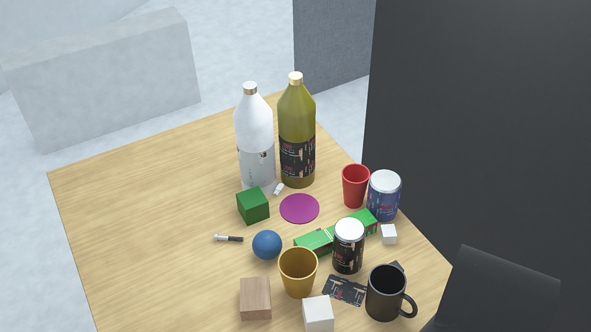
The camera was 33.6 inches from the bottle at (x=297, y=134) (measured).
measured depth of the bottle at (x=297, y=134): 33.6 inches
